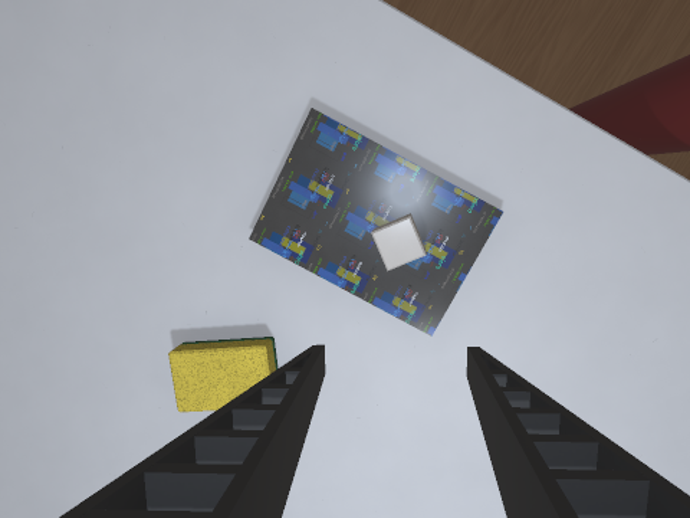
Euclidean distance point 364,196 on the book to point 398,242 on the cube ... 57 mm
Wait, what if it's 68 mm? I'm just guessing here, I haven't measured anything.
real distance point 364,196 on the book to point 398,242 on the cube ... 57 mm
